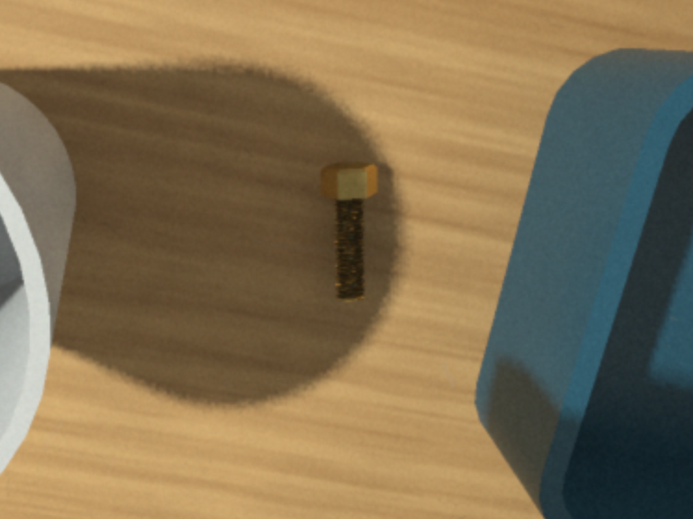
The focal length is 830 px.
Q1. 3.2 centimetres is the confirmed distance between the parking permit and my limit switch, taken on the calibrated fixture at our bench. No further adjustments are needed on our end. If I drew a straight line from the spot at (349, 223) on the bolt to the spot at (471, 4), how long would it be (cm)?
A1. Approximately 6.1cm

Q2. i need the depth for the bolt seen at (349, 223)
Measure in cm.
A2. Approximately 21.8cm

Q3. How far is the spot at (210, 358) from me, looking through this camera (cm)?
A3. Approximately 23.2cm

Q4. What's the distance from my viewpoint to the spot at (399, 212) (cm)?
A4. Approximately 22.9cm

